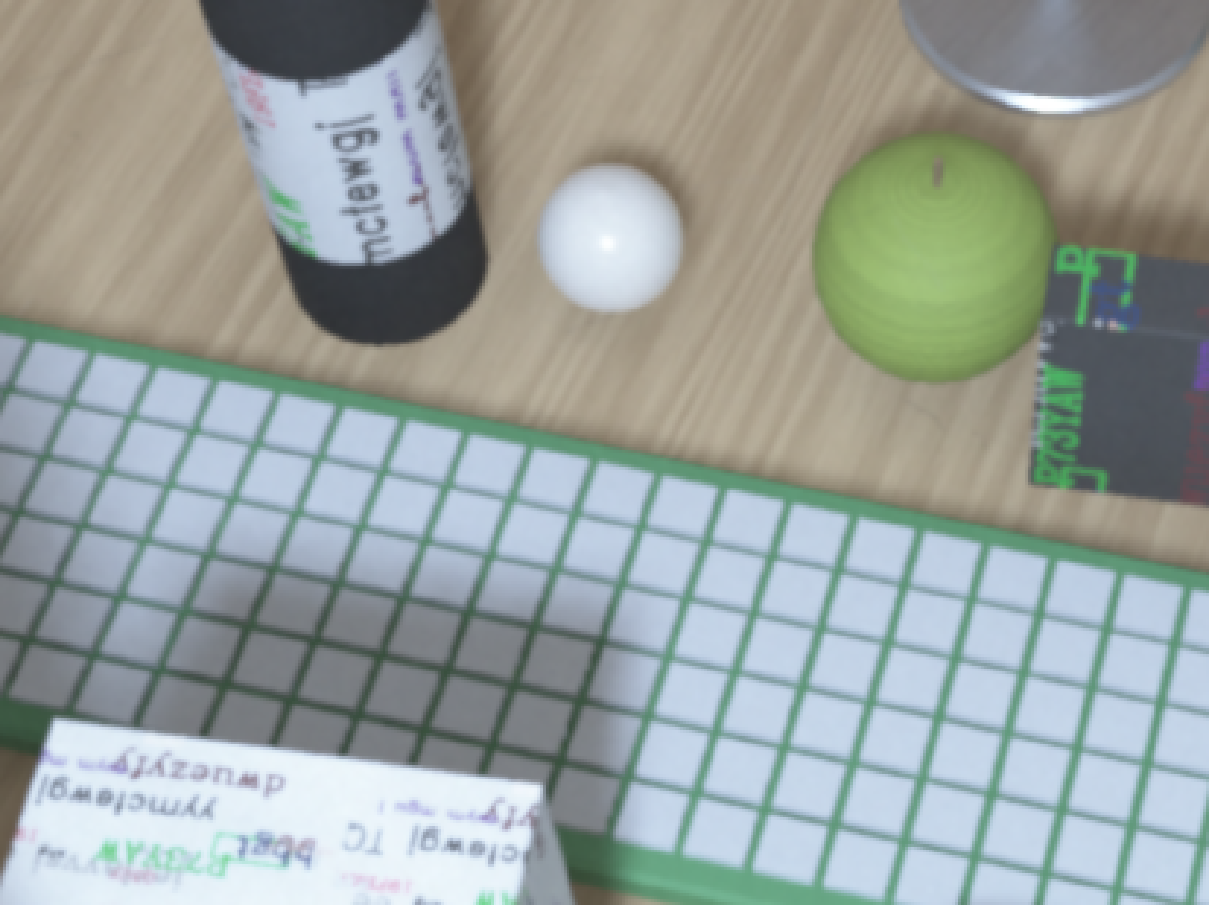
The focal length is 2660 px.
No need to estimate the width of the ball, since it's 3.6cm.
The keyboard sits 63cm from the camera.
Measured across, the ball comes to 3.6cm.
